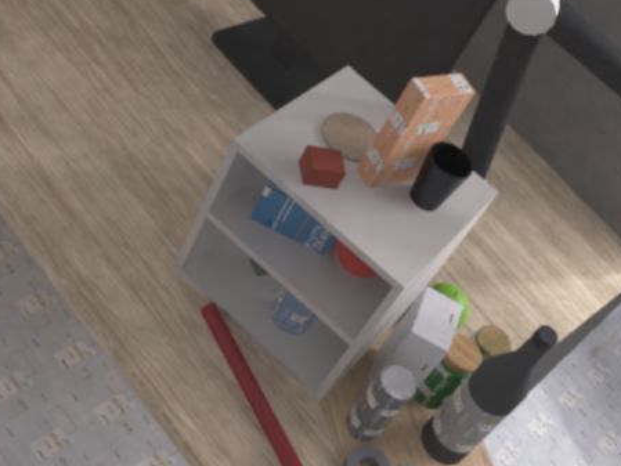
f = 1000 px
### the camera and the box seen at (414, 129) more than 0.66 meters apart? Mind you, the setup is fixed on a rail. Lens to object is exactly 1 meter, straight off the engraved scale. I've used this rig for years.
yes

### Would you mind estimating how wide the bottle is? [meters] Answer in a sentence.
For the bottle, the width is 0.06 meters.

